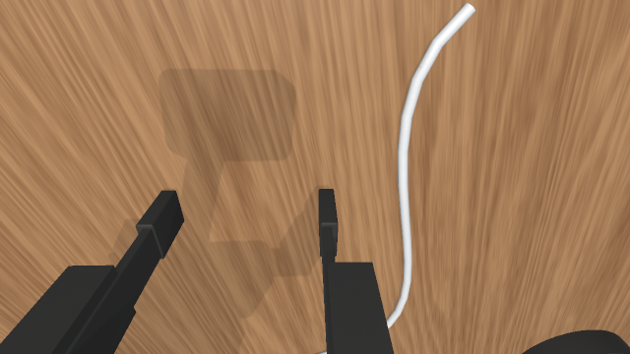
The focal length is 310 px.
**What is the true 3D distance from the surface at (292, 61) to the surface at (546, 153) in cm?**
~12 cm

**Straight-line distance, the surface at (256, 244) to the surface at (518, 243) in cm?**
~14 cm

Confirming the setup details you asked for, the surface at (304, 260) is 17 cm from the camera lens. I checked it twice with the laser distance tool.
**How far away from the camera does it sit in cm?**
17 cm

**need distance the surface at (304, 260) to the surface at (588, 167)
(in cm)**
~15 cm

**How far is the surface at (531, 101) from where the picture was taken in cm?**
~13 cm

